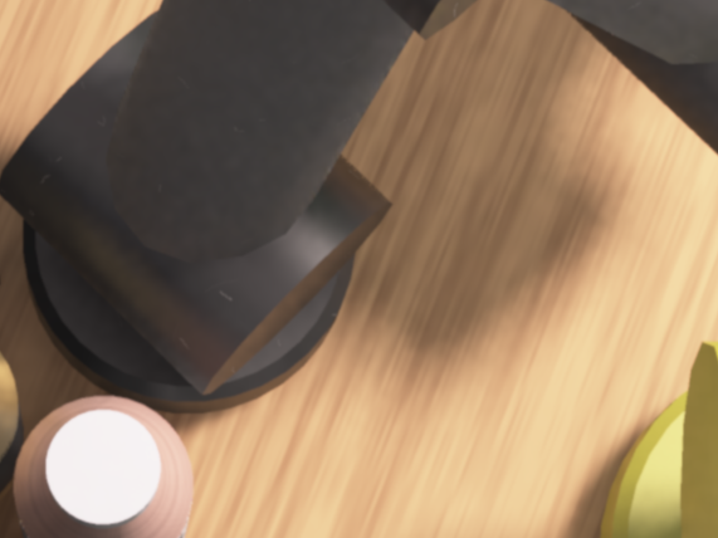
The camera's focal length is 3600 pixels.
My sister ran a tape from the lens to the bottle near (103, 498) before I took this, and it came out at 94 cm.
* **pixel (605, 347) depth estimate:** 110.1 cm.
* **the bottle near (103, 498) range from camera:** 94 cm.
